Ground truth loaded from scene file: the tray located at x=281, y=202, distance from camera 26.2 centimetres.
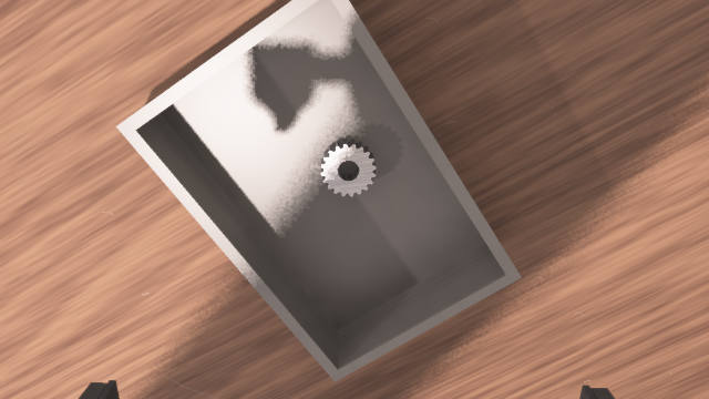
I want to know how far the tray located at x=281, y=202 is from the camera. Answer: The camera is 26.2 centimetres from the tray located at x=281, y=202.
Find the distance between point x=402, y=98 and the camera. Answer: That's 21.4 centimetres.
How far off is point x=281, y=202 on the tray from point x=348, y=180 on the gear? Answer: I get 3.5 centimetres.
